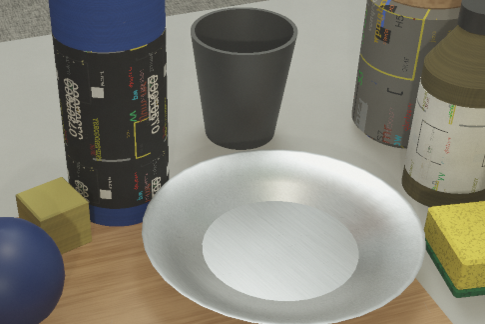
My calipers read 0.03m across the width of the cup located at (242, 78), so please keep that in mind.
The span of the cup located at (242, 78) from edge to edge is 0.03m.
